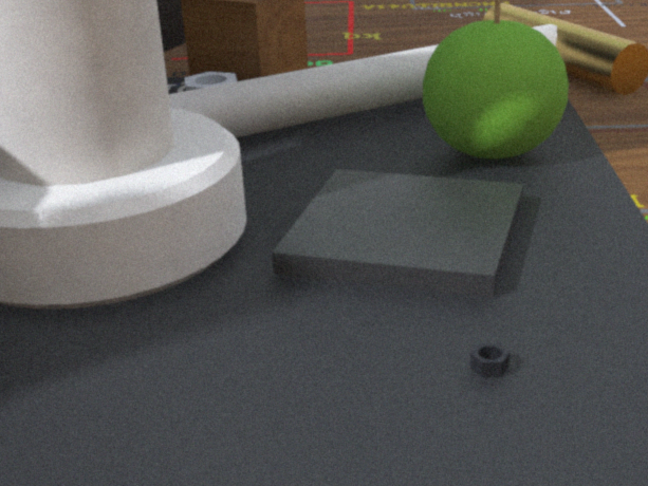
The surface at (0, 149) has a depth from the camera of 12.2 inches.
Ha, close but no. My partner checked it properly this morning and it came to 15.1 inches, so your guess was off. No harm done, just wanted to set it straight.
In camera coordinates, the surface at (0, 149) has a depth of 15.1 inches.
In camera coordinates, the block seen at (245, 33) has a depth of 24 inches.
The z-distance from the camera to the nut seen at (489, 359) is 12.7 inches.
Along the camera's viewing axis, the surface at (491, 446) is 11.5 inches out.
